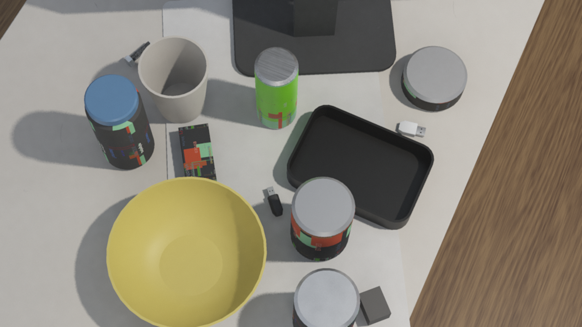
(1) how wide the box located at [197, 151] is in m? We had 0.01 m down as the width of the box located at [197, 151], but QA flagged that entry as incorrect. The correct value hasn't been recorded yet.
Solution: Looks like 0.039 m.
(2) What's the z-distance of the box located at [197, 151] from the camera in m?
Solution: Somewhere near 1.208 m.
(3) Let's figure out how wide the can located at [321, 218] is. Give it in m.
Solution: Something like 0.071 m.
